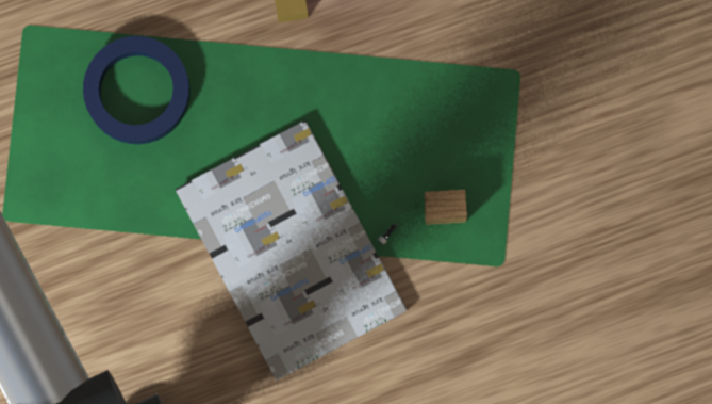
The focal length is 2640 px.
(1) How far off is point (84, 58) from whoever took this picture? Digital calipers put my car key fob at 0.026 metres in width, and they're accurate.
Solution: 2.73 metres
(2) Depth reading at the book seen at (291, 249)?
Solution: 2.69 metres
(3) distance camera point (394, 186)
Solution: 2.71 metres
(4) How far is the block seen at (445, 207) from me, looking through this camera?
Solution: 2.67 metres
